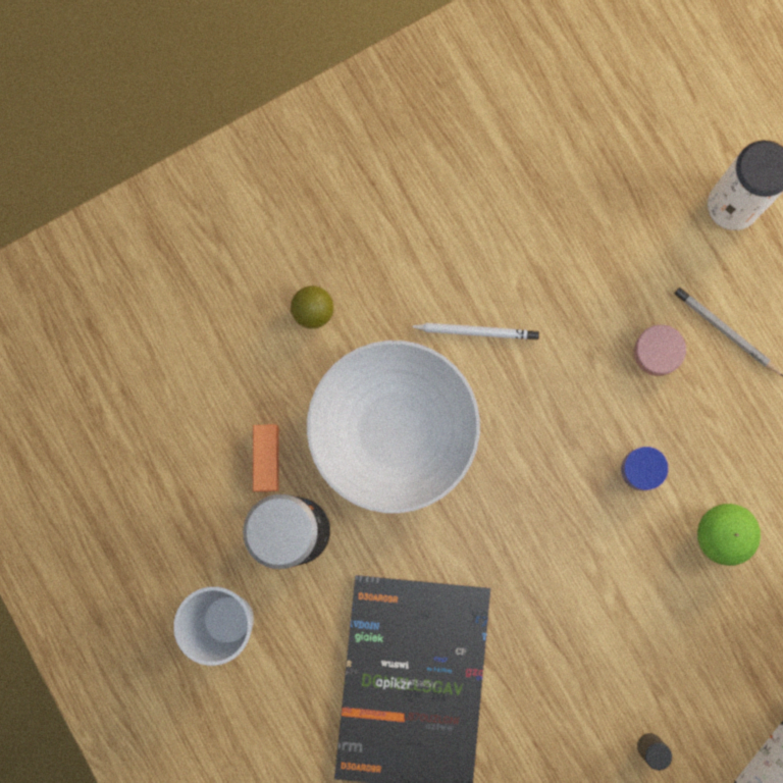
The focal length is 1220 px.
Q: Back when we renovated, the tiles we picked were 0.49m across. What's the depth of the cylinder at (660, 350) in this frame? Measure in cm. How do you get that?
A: True span ≈ 5.2 cm
Endpoints: (641, 369), (678, 331)
Span in pixels = sqrt((678 - 641)^2 + (369 - 331)^2) = 53 px
Depth = focal length * true span / span in pixels = 1220 * 5.2 / 53 = 119.7 cm
